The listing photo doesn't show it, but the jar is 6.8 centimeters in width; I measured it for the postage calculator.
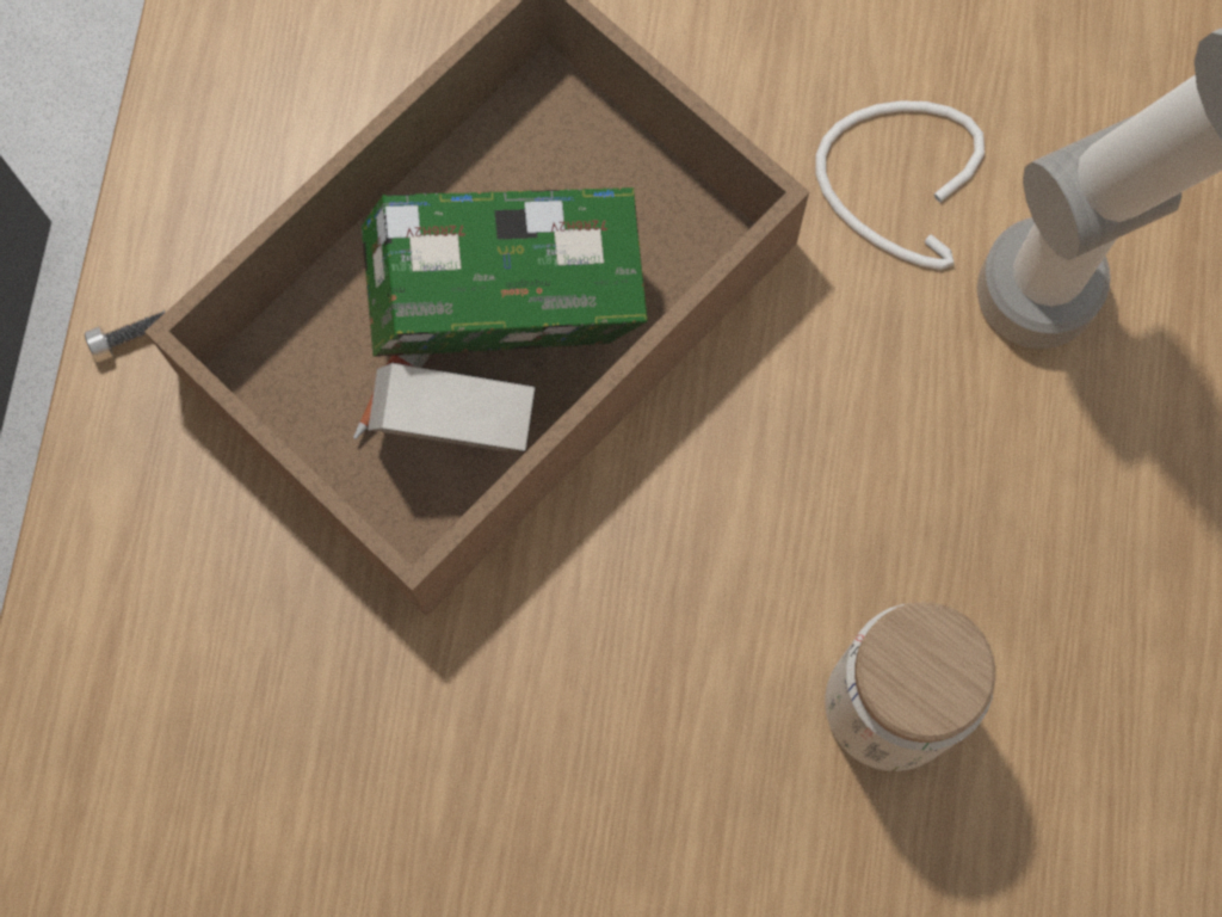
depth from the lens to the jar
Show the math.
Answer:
Actual size = 6.8 cm (from the question)
Edges: (858, 635), (961, 738)
Size in pixels = √((961 - 858)² + (738 - 635)²) = 146 px
Focal length ≈ 1880 px
Depth = focal length × actual size / size in pixels = 1880 × 6.8 / 146 = 87.6 cm
